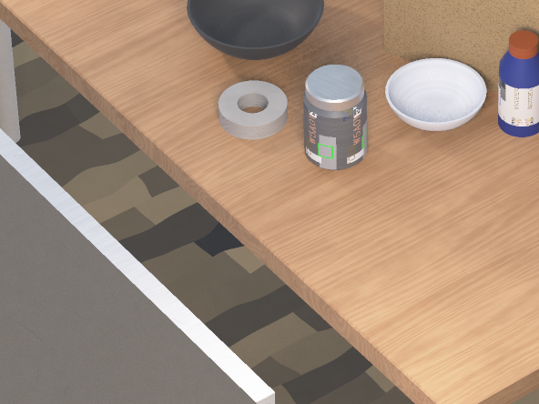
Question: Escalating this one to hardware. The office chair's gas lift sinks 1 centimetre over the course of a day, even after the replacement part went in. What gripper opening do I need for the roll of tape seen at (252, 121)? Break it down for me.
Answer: Depth ≈ 354.3 cm
Endpoints: (218, 110), (287, 110)
Size in the image = 287 - 218 = 69 px
Focal length ≈ 3460 px
Real size = depth × size in the image / focal length = 354.3 × 69 / 3460 = 7.1 cm
